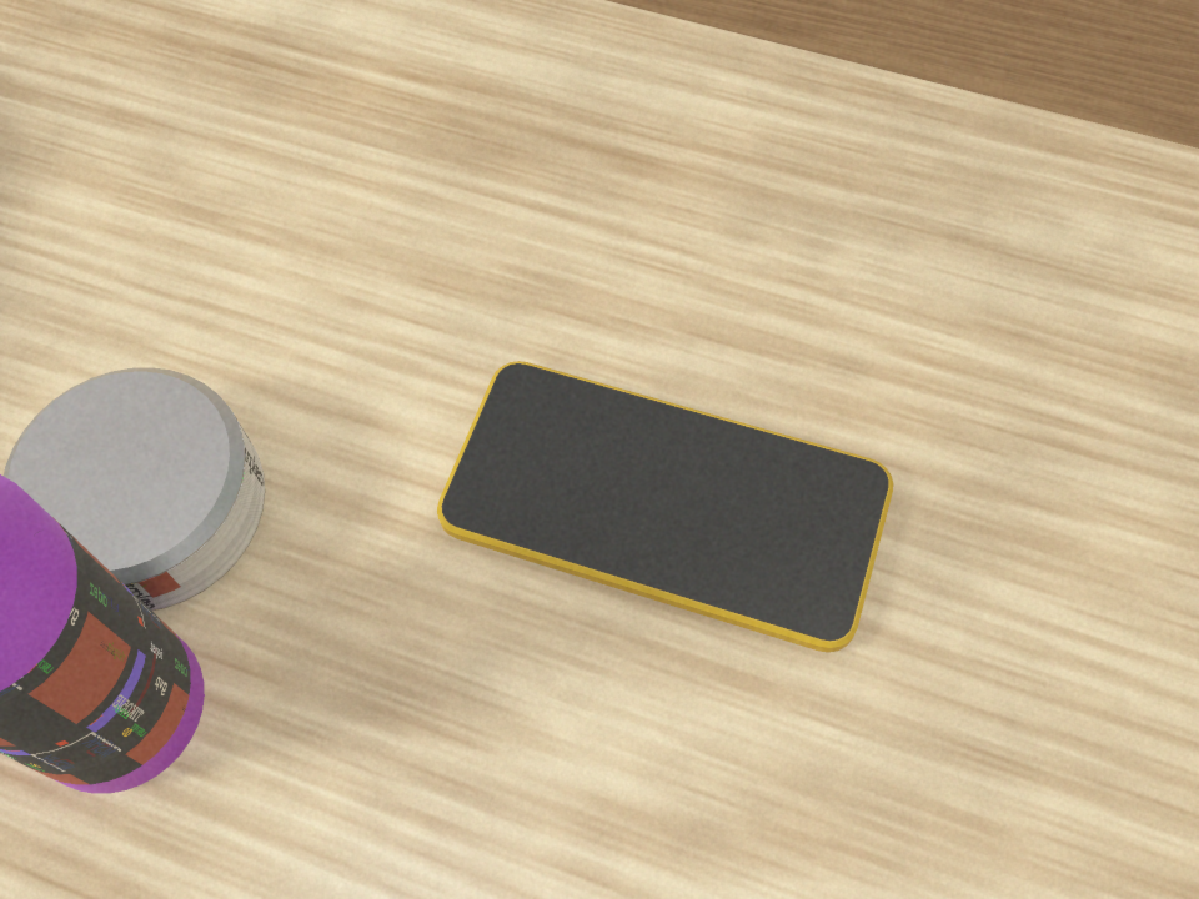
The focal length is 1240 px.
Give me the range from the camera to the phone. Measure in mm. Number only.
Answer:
449
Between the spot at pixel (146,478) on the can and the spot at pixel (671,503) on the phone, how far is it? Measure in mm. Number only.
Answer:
183
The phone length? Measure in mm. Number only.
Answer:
154
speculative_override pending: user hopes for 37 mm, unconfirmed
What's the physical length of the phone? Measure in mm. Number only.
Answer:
154
